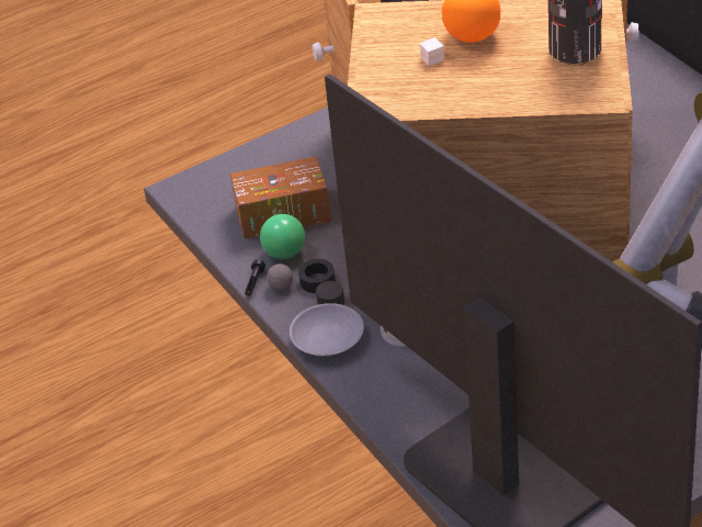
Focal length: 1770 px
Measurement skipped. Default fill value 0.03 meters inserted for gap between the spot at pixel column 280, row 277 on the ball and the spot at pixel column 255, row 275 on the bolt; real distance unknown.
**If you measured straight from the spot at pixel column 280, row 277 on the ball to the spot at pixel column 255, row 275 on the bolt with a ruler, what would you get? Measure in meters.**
0.05 meters.

